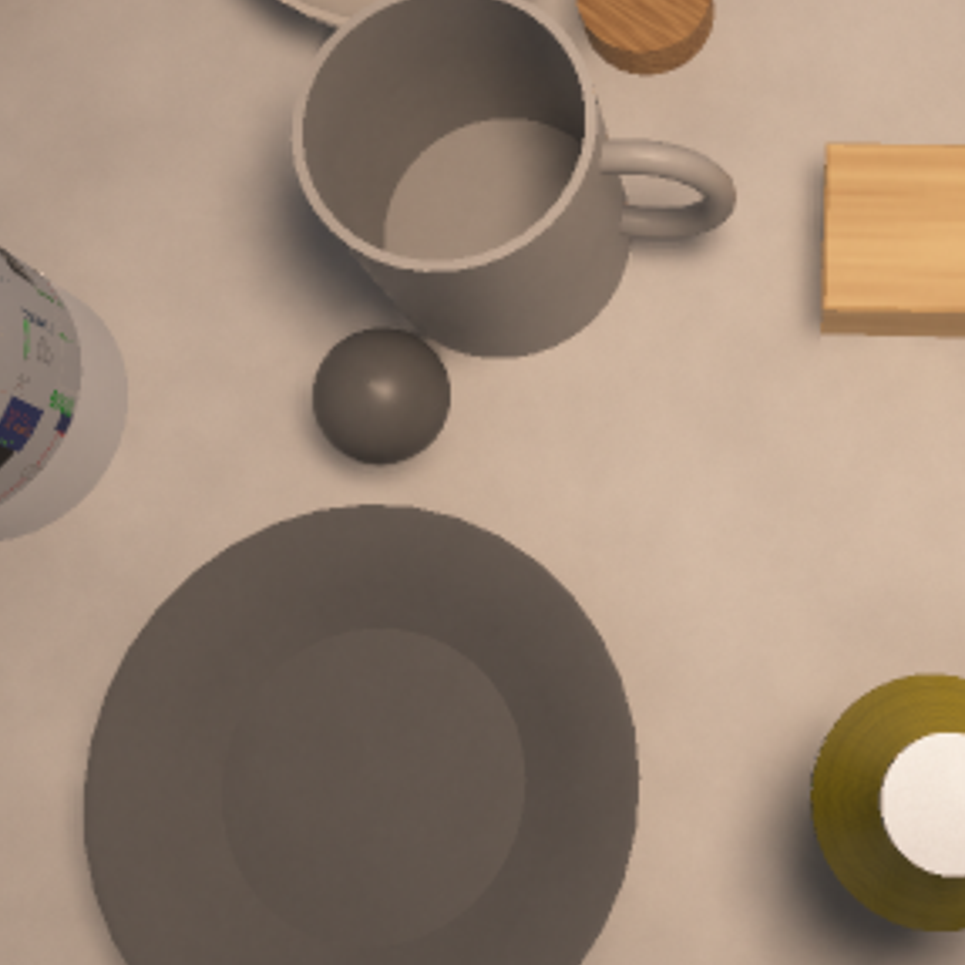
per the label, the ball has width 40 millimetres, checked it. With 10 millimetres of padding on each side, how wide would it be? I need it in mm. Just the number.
60
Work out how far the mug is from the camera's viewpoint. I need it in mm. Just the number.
596
